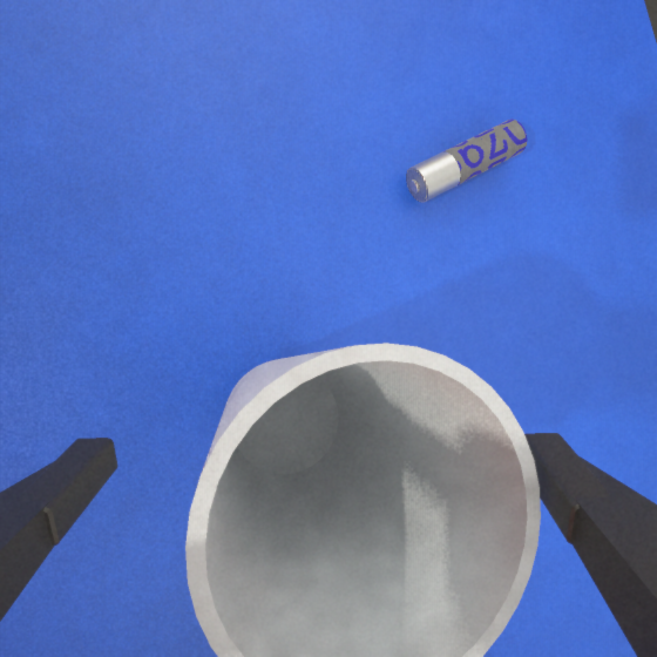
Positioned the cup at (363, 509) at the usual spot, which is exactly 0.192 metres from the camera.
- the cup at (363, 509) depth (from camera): 0.192 metres
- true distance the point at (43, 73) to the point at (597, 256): 0.319 metres
